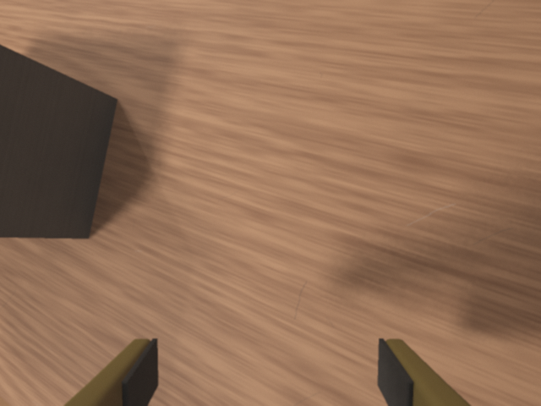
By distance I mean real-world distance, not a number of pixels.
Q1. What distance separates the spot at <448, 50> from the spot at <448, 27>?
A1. Around 11 mm

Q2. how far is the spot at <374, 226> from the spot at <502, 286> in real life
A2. Around 54 mm

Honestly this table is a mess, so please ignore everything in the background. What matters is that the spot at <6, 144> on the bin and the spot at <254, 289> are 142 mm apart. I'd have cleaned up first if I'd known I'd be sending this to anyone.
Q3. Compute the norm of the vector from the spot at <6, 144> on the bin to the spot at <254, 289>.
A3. 142 mm

